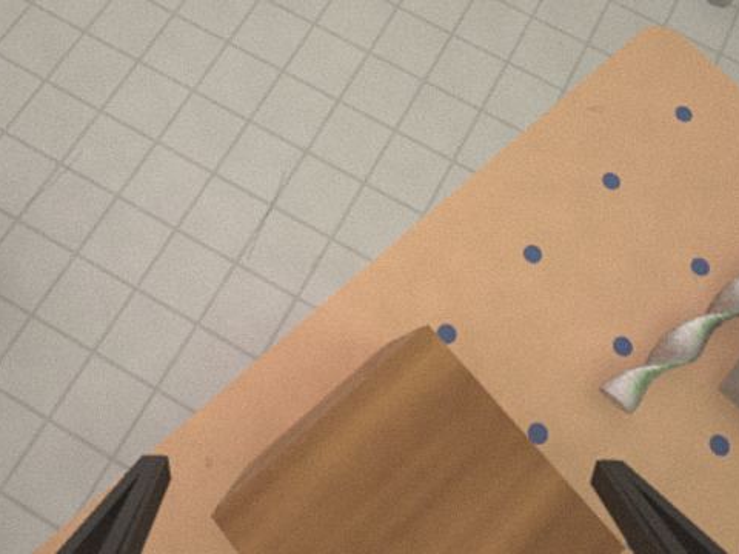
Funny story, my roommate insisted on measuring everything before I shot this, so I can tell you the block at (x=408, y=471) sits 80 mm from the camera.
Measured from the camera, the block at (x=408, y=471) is 80 mm away.
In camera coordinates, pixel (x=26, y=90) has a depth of 135 mm.
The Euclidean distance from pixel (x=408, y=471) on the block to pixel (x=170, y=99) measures 126 mm.
